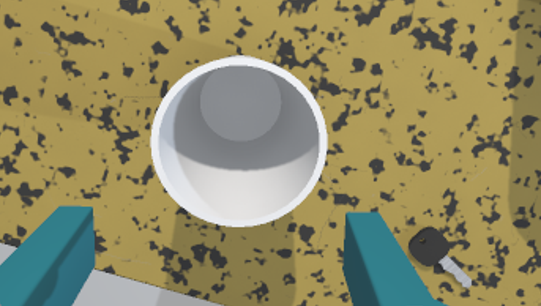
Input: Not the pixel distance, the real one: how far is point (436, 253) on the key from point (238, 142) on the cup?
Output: roughly 13 centimeters
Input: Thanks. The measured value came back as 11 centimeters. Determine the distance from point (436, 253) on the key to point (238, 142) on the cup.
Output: 11 centimeters, going by the figure you gave.
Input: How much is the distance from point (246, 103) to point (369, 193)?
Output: It comes to 7.3 centimeters.
